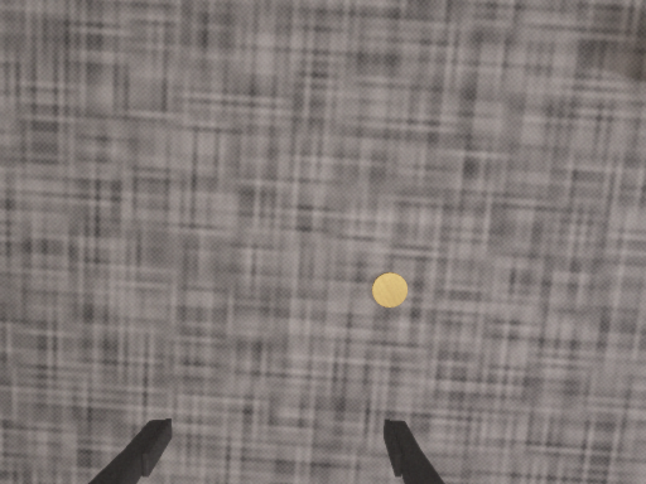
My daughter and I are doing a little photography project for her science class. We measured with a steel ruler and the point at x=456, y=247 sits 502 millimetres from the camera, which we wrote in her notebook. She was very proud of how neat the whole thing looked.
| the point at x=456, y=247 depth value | 502 millimetres |
